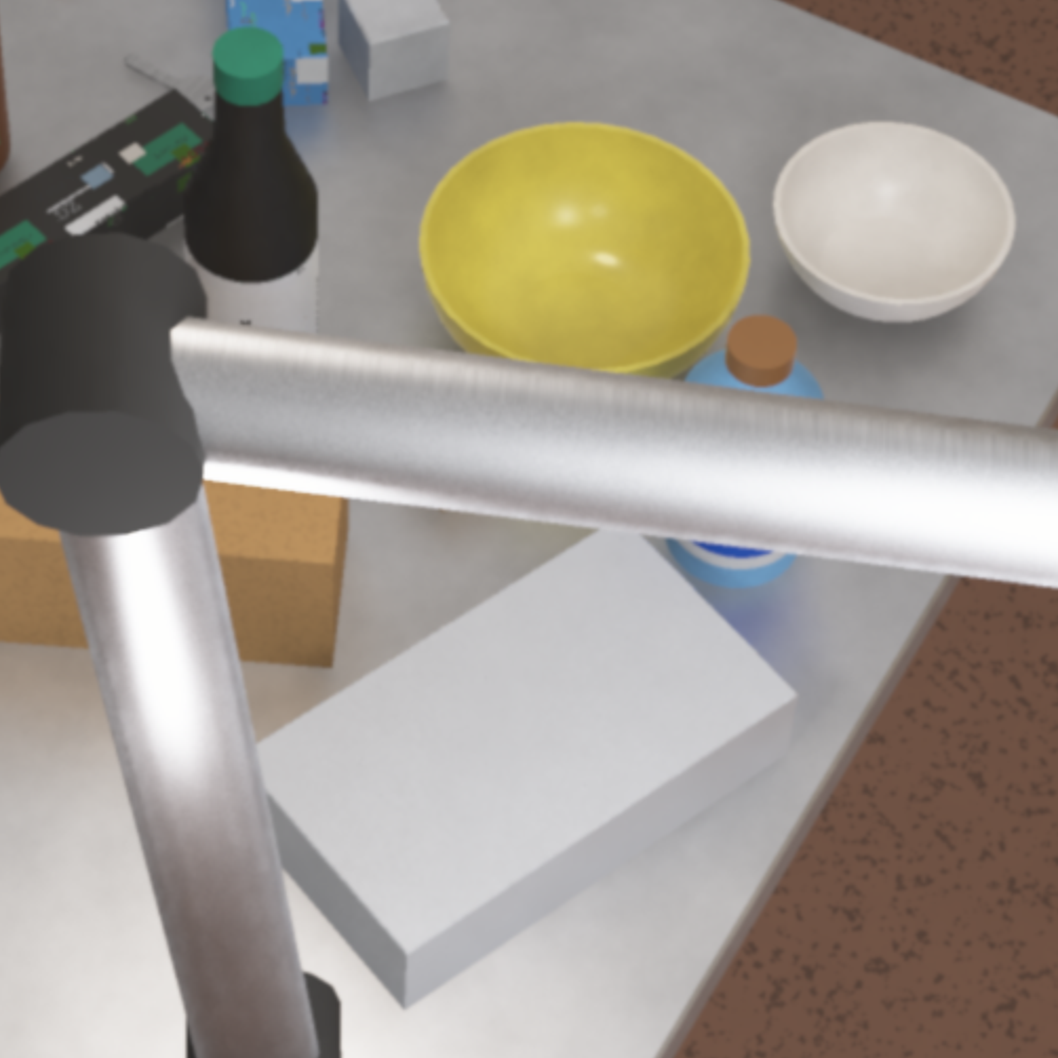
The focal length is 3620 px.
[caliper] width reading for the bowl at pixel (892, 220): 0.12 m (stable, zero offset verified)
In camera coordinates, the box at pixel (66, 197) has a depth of 1.84 m.
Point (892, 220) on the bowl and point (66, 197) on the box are 0.43 m apart.
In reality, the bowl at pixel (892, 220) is 0.12 m wide.
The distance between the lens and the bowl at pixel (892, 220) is 1.89 m.
